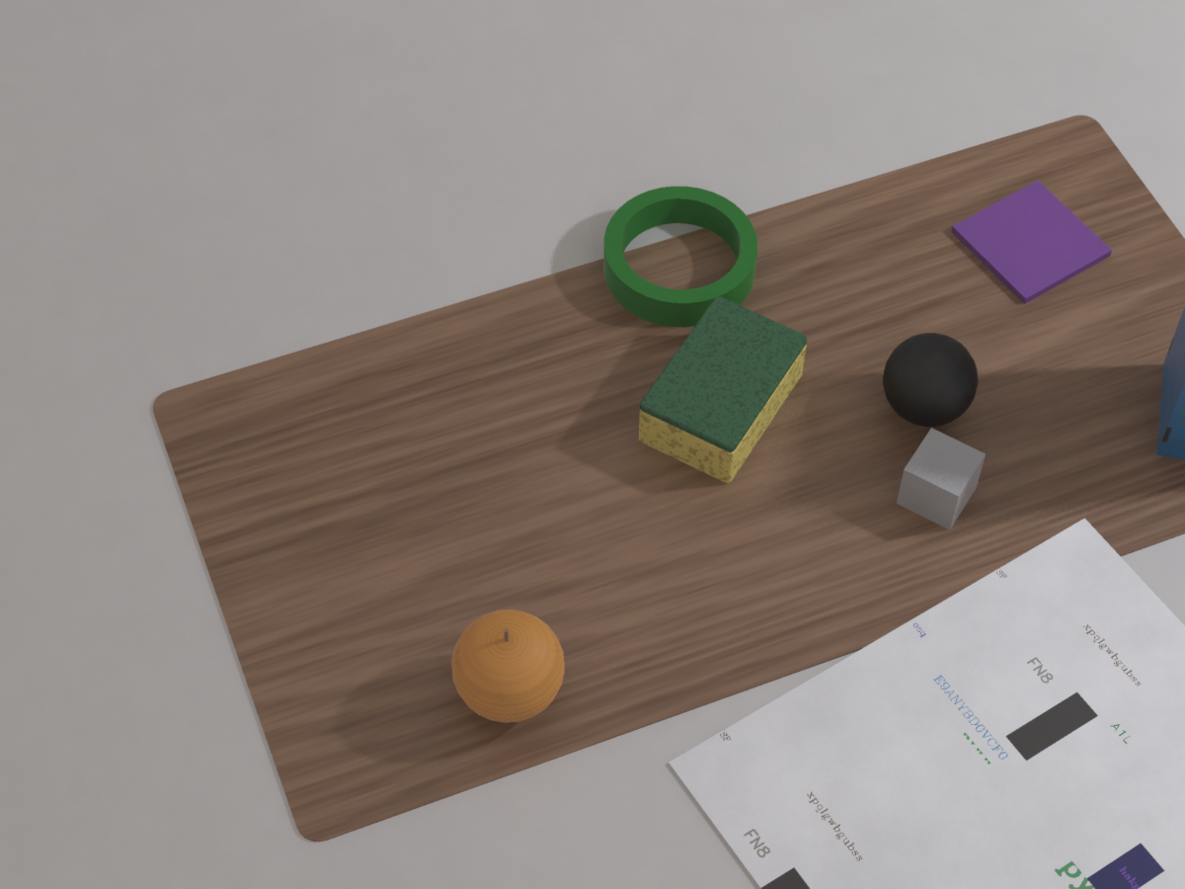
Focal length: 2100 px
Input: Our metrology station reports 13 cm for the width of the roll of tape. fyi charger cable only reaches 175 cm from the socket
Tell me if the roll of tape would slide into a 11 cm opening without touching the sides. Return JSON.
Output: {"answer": false}
